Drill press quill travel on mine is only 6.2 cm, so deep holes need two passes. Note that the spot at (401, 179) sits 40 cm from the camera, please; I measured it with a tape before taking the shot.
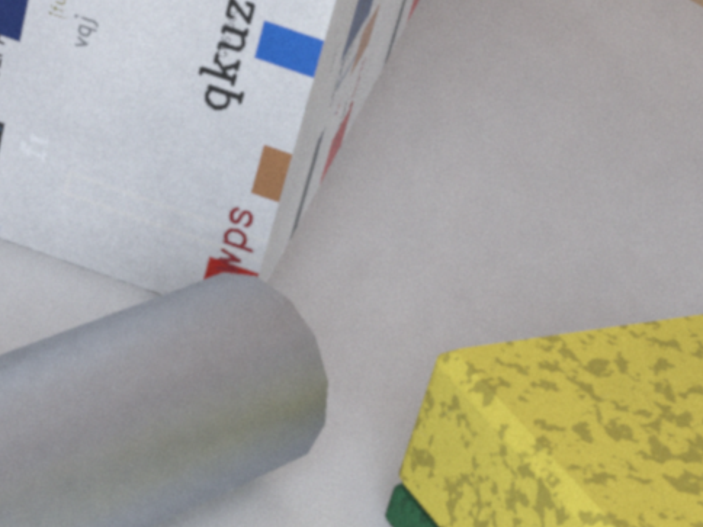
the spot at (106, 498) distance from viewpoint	28 cm
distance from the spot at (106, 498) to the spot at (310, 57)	8 cm
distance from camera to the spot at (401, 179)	40 cm
